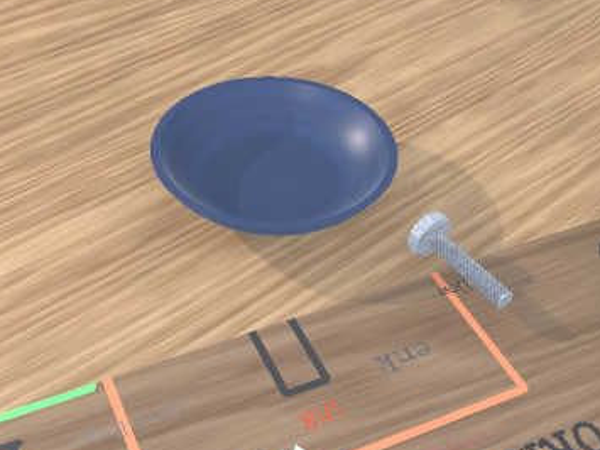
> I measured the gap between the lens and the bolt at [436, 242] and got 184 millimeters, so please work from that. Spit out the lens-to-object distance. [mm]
184 millimeters
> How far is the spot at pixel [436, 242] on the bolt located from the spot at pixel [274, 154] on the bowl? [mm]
around 50 millimeters
